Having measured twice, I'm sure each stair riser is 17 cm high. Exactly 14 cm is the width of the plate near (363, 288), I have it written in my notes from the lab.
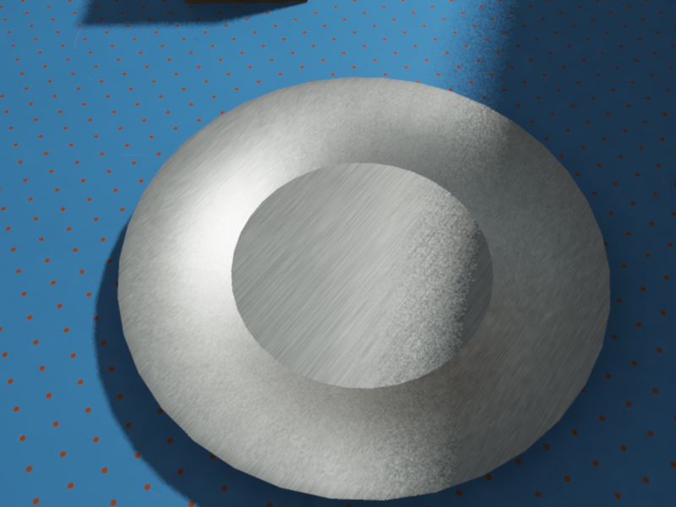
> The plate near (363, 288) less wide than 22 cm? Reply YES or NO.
YES.
